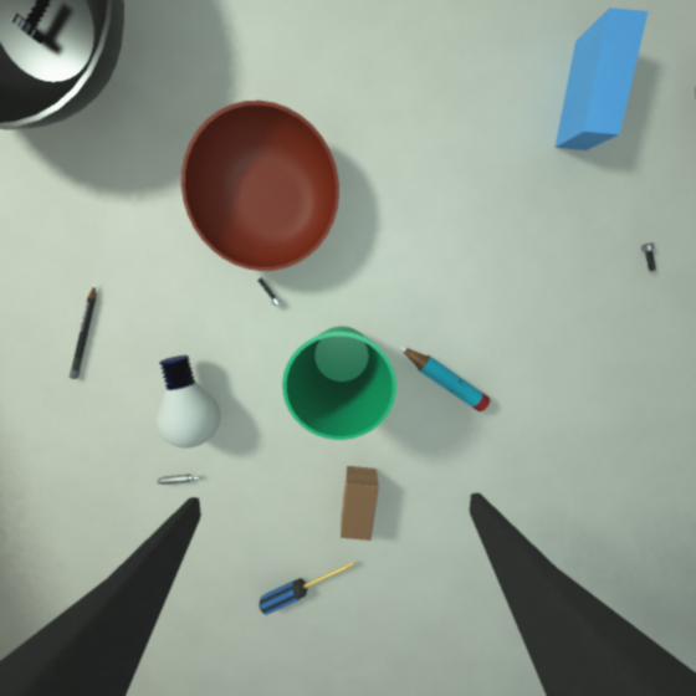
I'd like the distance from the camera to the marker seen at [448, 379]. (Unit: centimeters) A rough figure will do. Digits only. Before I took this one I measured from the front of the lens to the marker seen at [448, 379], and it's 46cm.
46
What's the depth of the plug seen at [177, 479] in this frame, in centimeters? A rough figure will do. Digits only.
51
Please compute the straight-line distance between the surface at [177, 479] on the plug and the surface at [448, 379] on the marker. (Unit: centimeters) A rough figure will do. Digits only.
42
